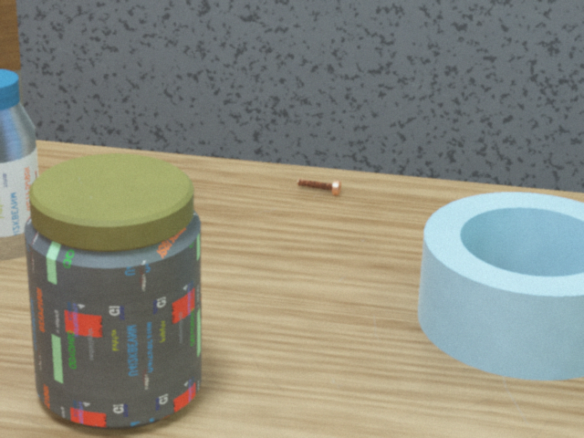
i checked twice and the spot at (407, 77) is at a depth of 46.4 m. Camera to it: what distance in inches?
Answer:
That 46.4 m doesn't fit this picture. I'd estimate 46.4 inches.
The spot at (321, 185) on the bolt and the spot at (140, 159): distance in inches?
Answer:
~9.2 inches
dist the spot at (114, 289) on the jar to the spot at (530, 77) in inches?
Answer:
~26.8 inches
